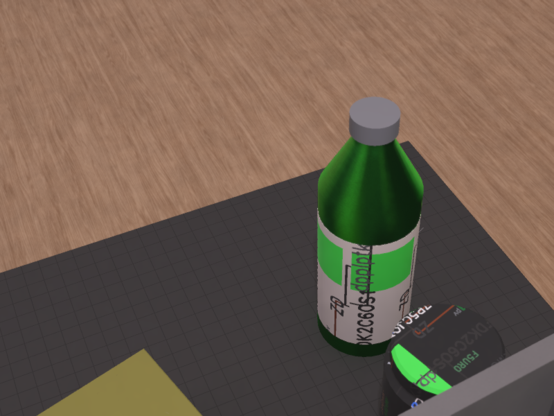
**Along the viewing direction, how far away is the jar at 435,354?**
Roughly 50.4 centimetres.

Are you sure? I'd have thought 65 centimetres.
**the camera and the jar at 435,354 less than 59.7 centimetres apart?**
Yes.

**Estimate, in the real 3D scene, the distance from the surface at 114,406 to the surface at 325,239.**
Roughly 16.8 centimetres.

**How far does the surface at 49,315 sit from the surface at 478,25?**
Roughly 212.1 centimetres.

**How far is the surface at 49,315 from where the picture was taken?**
Roughly 66.9 centimetres.

